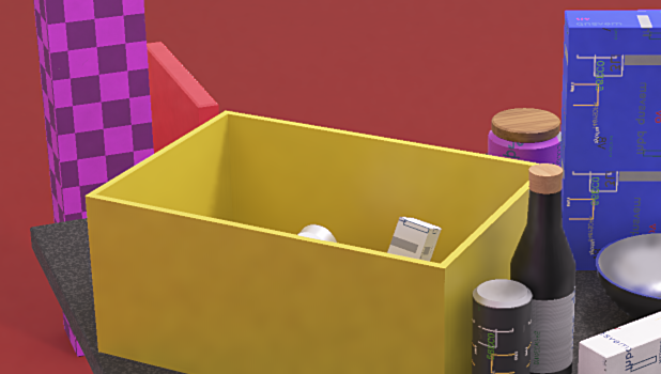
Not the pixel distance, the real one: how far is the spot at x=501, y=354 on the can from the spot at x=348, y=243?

Close to 0.36 m.

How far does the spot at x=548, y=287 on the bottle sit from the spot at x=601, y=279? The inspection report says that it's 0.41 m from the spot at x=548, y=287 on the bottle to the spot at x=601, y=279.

Straight line: 0.41 m.

